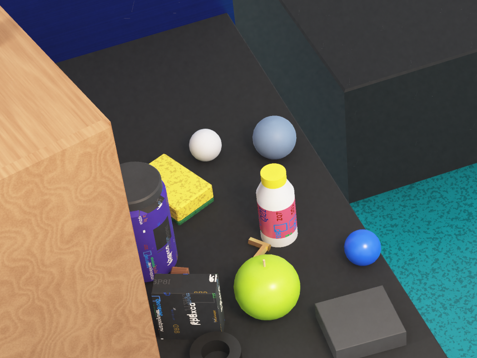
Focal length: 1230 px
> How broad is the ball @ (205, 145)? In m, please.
0.04 meters.
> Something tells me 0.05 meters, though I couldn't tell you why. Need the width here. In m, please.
0.04 meters.
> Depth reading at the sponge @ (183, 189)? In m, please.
1.55 meters.
